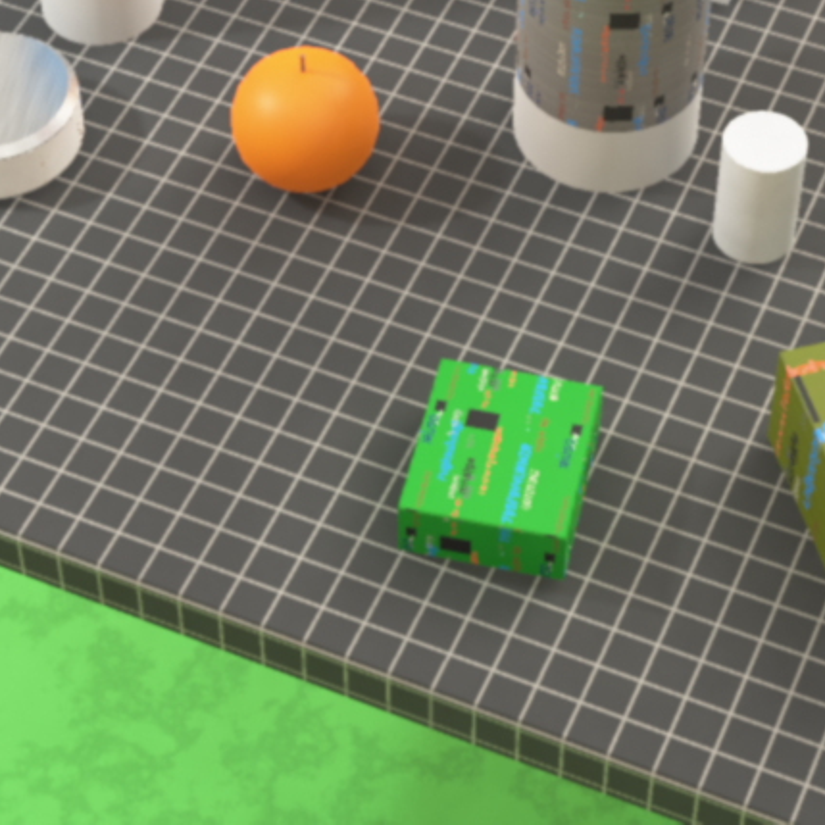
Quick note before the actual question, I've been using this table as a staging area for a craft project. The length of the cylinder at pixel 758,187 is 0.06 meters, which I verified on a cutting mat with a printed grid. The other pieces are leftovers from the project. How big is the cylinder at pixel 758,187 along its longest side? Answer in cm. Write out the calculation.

Real span = 6.0 cm (your figure)
Answer: 6.0 cm
